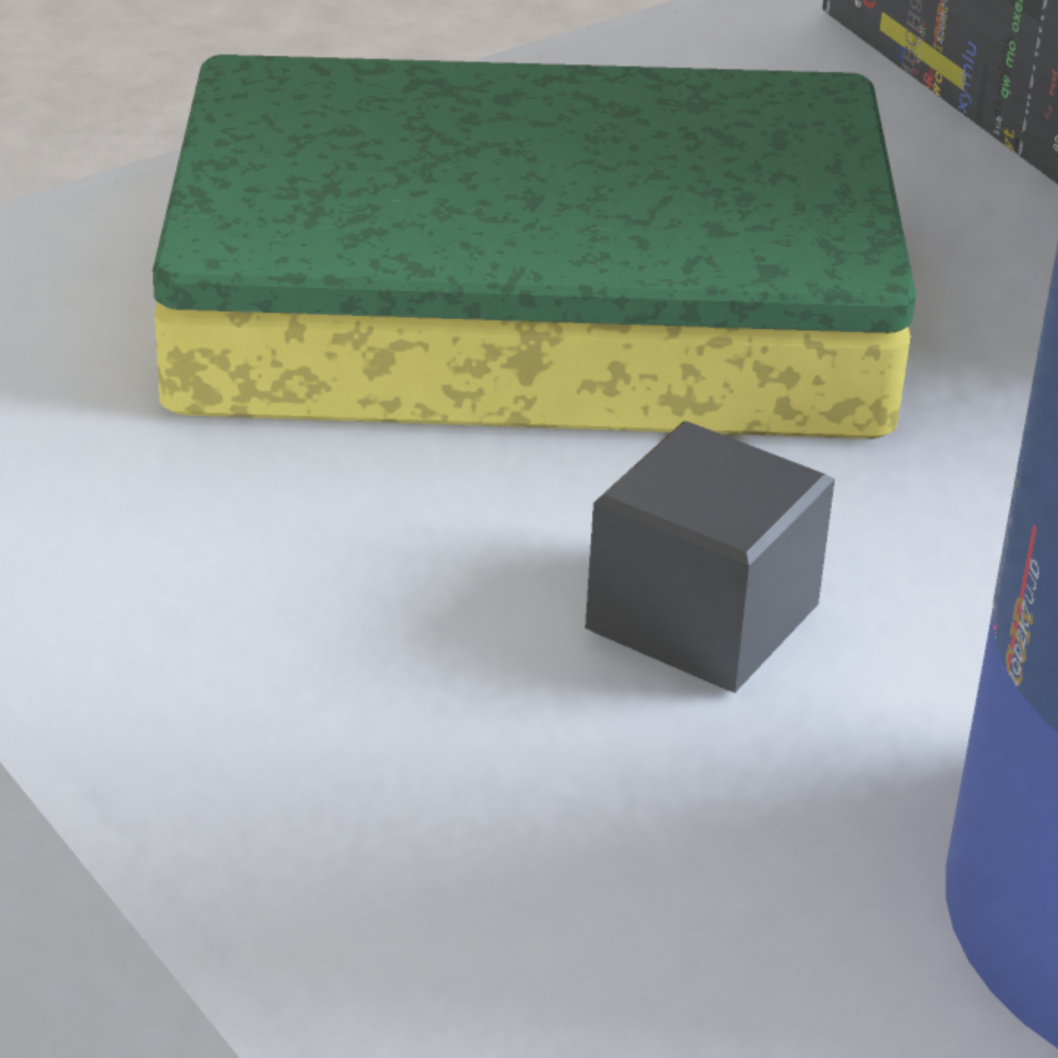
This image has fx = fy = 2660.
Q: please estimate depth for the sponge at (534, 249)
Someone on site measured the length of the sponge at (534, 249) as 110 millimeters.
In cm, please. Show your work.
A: True size = 11.0 cm (your figure)
Edge pixels: (162, 231), (909, 257)
Size in pixels = sqrt((909 - 162)**2 + (257 - 231)**2) = 747 px
Depth = focal length * true size / size in pixels = 2660 * 11.0 / 747 = 39.2 cm
